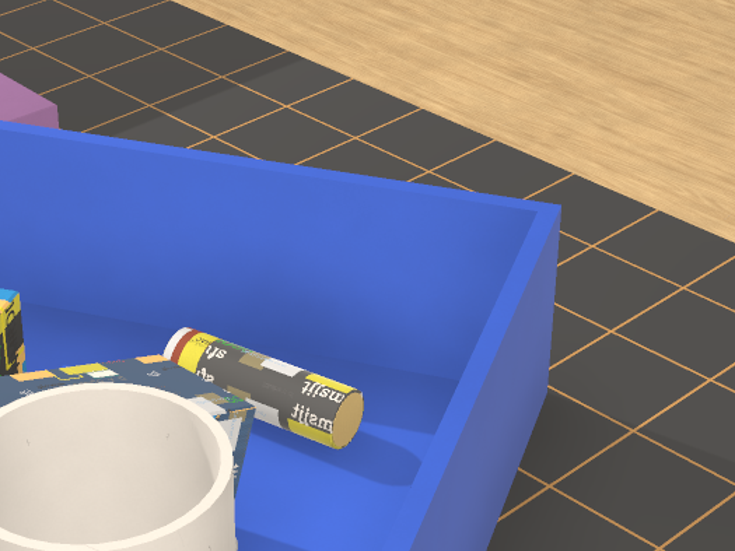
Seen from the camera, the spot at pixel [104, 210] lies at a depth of 66.7 centimetres.
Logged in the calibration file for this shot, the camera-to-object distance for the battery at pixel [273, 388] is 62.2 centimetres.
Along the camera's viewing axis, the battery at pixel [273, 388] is 62.2 centimetres out.
